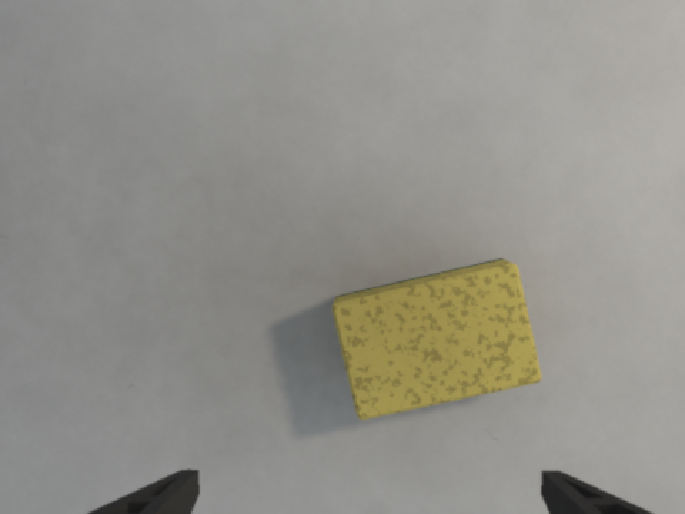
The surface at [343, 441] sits 44 cm from the camera.
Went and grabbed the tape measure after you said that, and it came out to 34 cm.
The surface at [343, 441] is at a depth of 34 cm.
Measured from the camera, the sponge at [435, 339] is 31 cm away.
